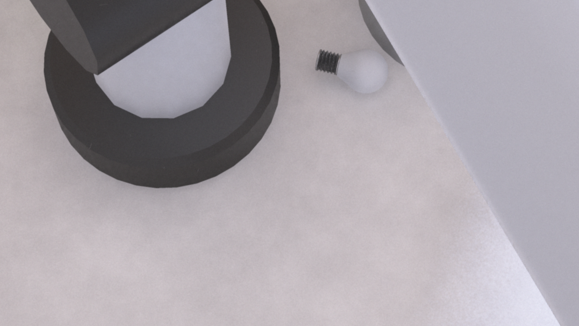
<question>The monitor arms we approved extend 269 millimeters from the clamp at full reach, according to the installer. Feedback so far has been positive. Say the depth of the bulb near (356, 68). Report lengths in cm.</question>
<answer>74</answer>
